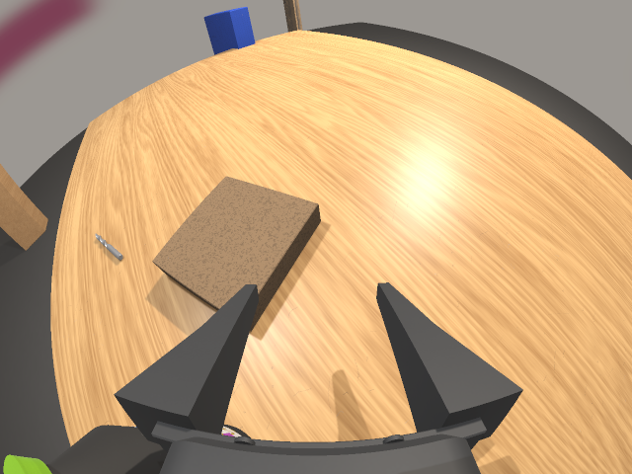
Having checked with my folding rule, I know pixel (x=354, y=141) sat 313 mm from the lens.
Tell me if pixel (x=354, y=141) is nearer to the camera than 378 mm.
yes
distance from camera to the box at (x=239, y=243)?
206 mm
